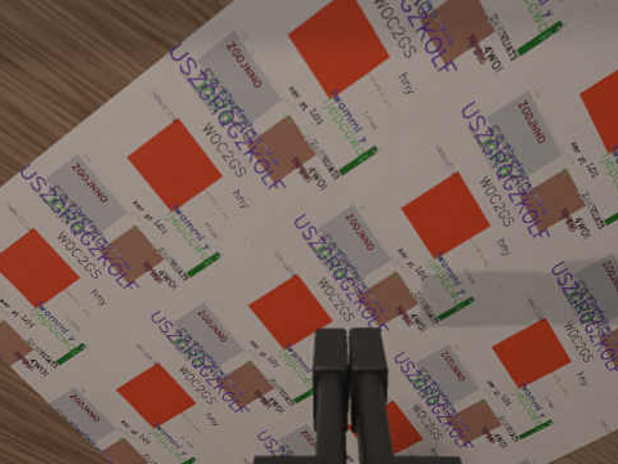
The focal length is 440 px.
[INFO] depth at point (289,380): 17.3 cm.
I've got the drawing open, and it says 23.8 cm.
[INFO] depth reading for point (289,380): 23.8 cm.
